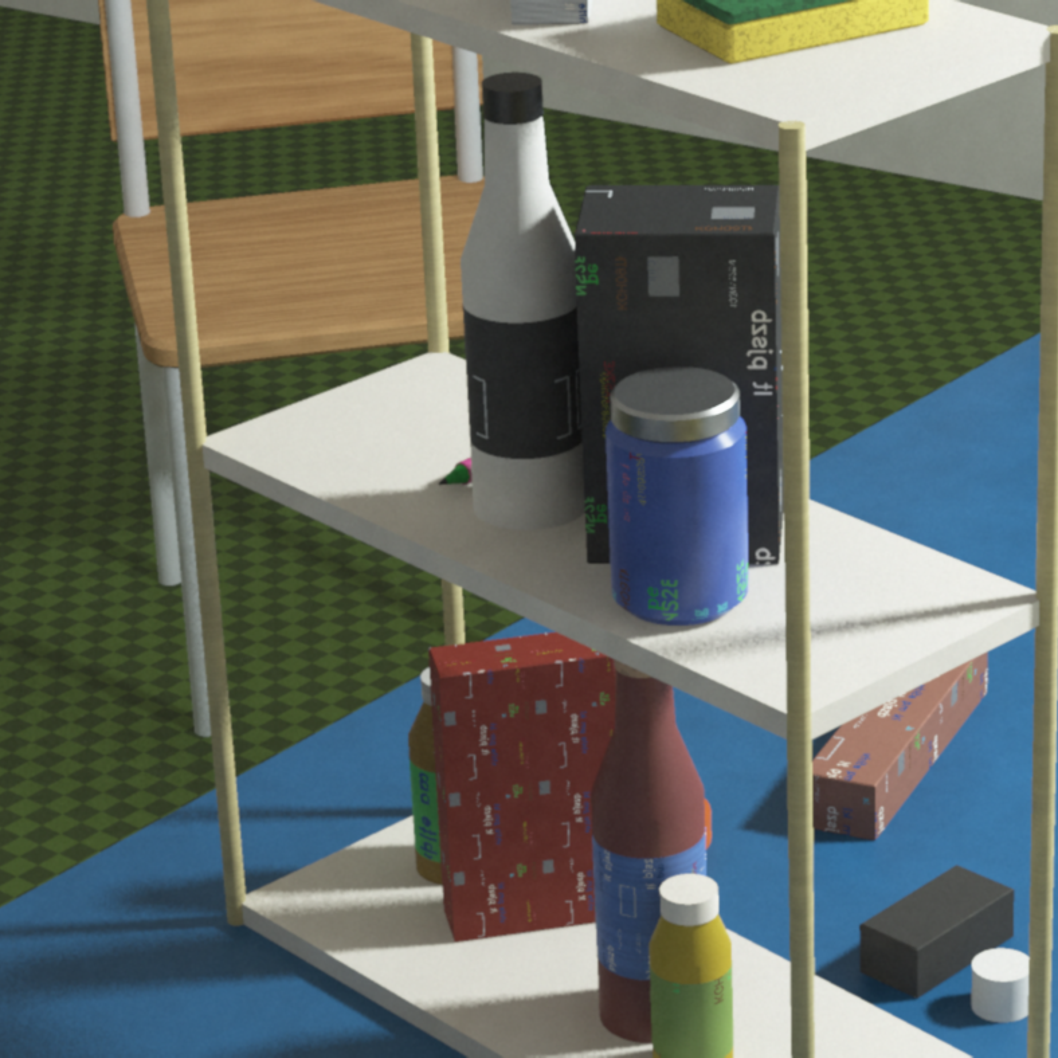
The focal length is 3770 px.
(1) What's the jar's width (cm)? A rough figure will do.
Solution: approximately 7 cm
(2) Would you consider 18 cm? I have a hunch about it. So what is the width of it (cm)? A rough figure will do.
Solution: approximately 7 cm
